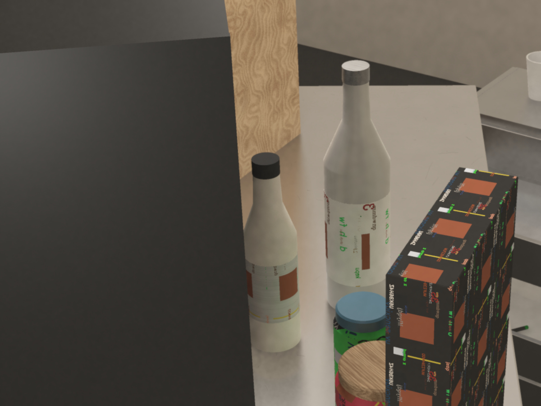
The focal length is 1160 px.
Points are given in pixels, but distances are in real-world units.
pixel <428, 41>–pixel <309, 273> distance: 267.5 cm
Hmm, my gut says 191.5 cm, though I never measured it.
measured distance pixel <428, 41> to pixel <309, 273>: 267.5 cm
